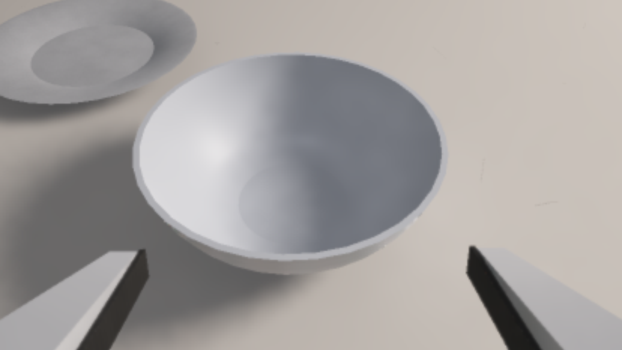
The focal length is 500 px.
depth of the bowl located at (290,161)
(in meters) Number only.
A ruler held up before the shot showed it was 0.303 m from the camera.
0.303
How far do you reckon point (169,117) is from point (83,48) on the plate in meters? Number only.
0.175
